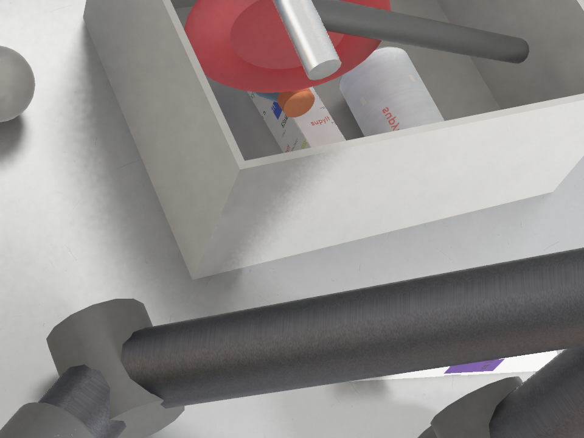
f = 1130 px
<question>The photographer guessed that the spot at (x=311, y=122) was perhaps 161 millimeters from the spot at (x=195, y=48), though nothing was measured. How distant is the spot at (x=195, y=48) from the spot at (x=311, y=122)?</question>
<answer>136 millimeters.</answer>
